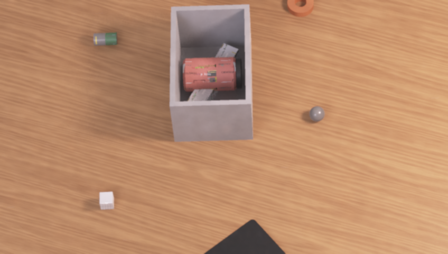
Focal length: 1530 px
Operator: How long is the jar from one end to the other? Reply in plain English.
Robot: I'd put the jar at 0.15 m.
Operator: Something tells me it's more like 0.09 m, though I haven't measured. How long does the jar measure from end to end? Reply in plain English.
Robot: About 0.15 m, I think.
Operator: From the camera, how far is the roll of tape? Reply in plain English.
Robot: 4.07 m from the camera.
